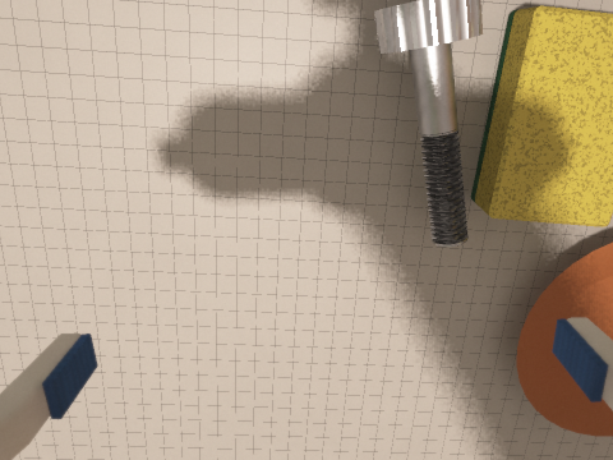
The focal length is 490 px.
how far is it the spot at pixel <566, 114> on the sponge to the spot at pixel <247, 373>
0.241 metres or so.
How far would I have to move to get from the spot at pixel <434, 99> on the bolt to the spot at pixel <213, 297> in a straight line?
roughly 0.173 metres
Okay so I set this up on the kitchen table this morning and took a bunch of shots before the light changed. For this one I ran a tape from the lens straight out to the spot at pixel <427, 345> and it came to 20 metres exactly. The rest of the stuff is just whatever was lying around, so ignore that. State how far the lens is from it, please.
About 0.318 metres, going by the photo. Is 20 metres a typo?
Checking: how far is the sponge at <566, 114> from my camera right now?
Close to 0.234 metres.
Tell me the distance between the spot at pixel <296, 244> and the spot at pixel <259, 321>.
Looks like 0.057 metres.
